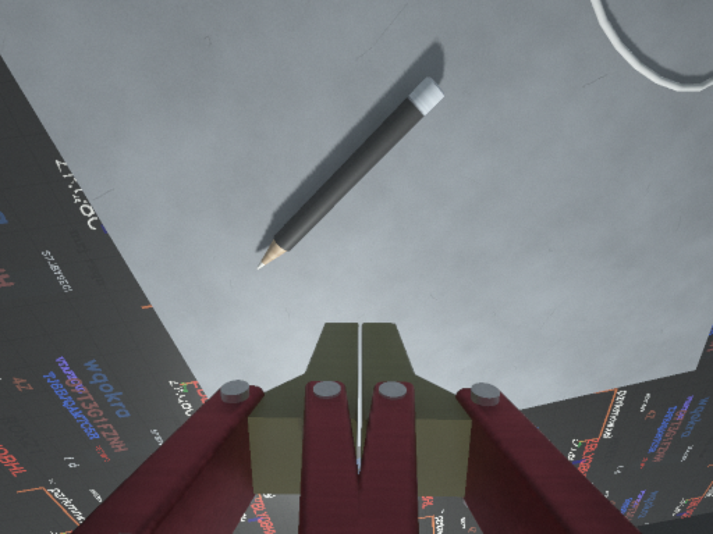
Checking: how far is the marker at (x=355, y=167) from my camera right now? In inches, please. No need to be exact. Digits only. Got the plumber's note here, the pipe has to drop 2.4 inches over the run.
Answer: 8
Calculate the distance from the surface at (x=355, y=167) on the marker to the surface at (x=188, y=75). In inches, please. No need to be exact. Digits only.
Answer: 3
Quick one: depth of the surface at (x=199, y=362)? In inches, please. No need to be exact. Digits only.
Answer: 11
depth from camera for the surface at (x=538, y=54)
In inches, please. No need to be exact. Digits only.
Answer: 8
